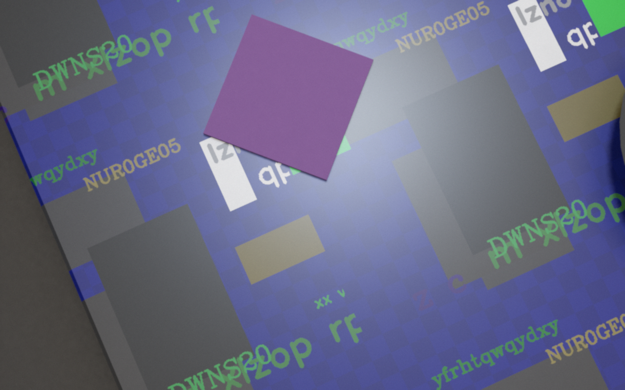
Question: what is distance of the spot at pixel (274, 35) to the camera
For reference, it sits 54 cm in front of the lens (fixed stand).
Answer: 54 cm

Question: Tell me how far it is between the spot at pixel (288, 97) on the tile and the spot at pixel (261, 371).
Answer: 13 cm

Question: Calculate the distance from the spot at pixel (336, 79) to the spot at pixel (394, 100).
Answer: 3 cm

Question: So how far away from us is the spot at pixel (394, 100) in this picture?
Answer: 54 cm

